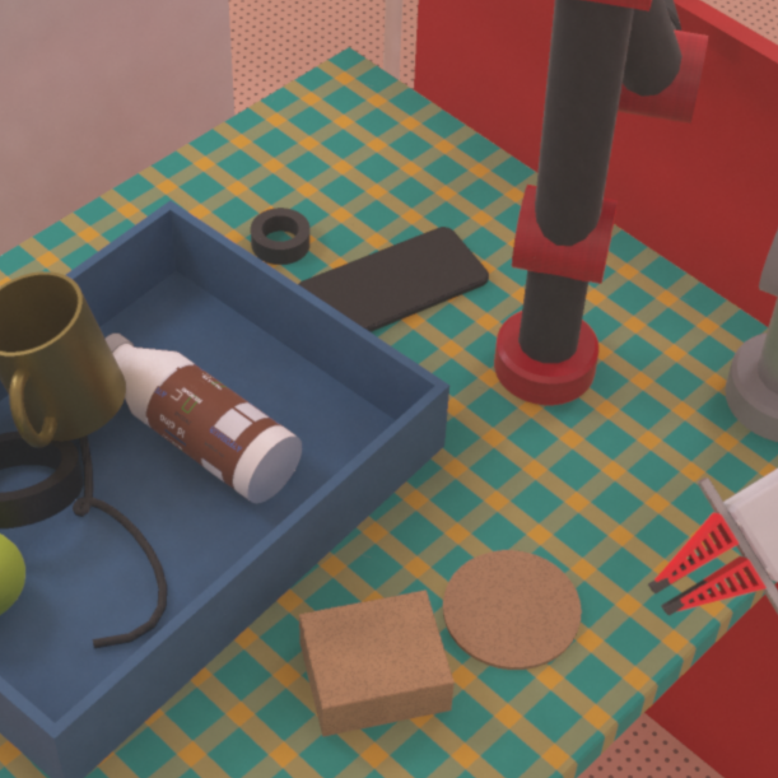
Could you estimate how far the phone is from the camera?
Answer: Close to 4.8 feet.
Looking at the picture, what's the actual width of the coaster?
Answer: Just about 0.3 feet.
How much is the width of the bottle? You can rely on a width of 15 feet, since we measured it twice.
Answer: It looks closer to 0.2 feet, so I'd double-check that 15 feet.
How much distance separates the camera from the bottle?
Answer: Its depth is about 4.2 feet.
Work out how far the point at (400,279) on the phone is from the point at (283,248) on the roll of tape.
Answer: They're about 0.3 feet apart.
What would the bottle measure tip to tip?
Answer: It comes to about 0.6 feet.
